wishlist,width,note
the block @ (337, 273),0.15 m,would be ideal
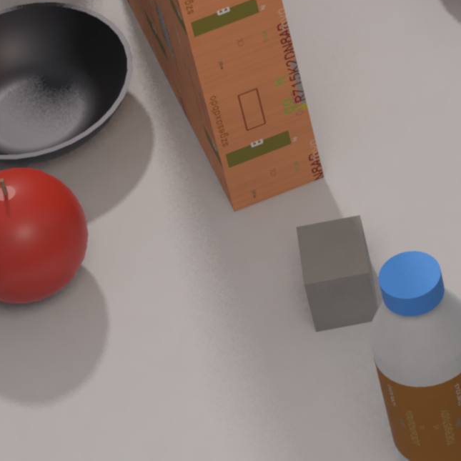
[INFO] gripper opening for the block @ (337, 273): 0.04 m
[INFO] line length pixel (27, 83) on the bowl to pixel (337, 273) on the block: 0.27 m
